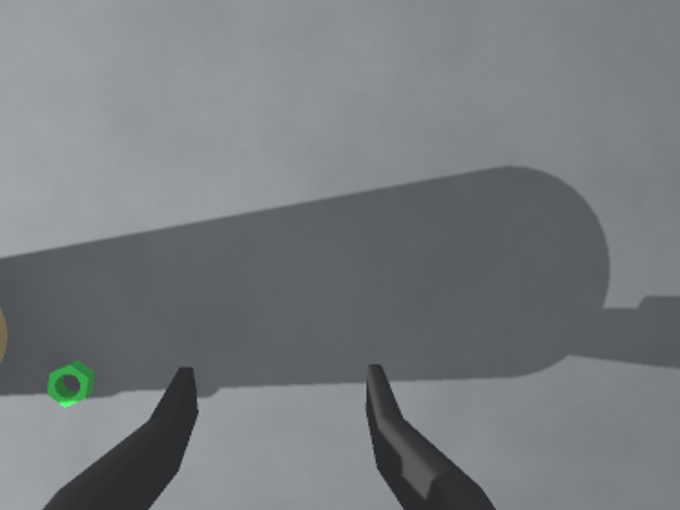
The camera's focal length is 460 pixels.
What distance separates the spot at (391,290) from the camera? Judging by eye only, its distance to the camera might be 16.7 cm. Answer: Its depth is about 21.9 cm.
